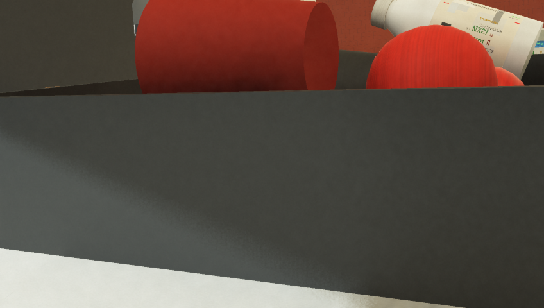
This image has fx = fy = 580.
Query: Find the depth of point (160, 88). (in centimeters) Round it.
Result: 32
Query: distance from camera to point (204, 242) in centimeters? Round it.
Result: 24
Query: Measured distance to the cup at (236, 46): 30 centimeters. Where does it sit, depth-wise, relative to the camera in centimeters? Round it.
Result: 30
